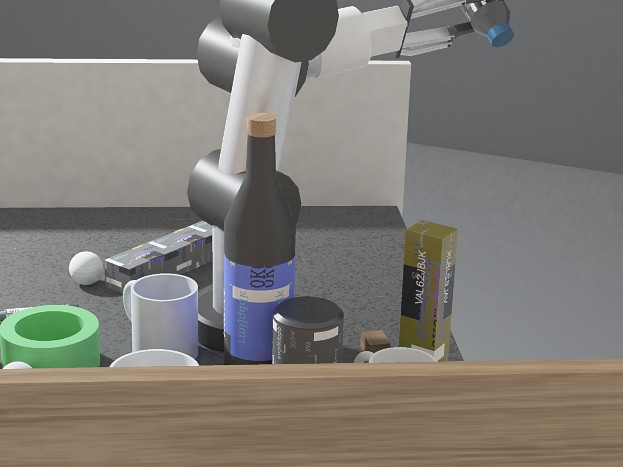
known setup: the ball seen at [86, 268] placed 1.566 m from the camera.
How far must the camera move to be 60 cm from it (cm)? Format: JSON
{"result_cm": 96.6}
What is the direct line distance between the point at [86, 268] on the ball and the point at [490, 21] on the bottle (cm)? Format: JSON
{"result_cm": 59.2}
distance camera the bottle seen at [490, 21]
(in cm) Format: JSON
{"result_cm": 150.3}
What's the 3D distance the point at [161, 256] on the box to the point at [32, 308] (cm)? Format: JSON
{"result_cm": 22.5}
